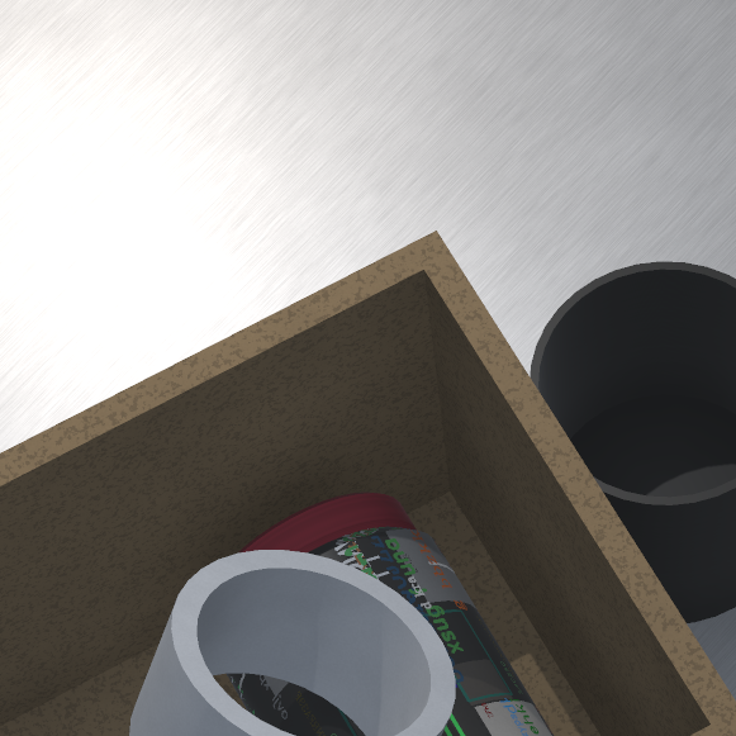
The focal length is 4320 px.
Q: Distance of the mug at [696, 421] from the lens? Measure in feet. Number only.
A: 5
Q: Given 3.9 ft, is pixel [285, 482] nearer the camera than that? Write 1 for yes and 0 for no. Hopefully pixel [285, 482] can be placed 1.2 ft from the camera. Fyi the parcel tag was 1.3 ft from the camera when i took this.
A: 0
